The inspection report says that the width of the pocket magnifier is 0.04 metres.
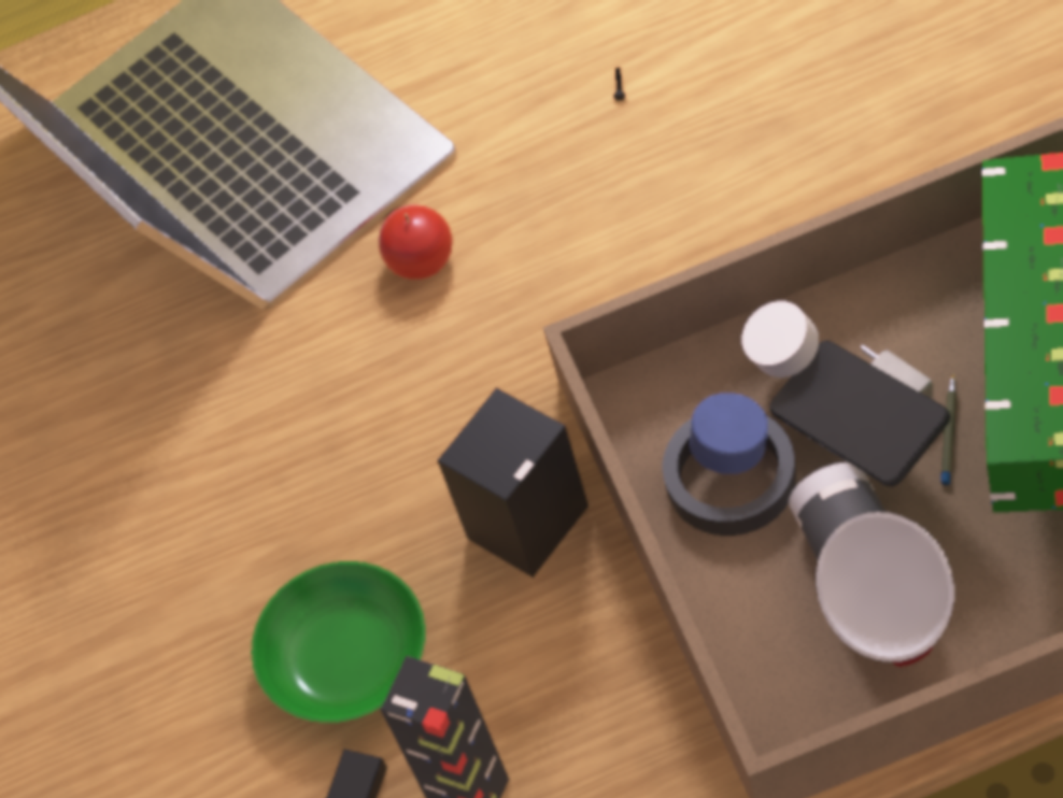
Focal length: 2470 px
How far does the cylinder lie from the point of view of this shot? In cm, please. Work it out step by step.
Actual span: about 5.6 cm
Endpoints: (690, 433), (766, 433)
Span in pixels = 766 - 690 = 76 px
Distance from the camera = focal length * actual span / span in pixels = 2470 * 5.6 / 76 = 182.0 cm
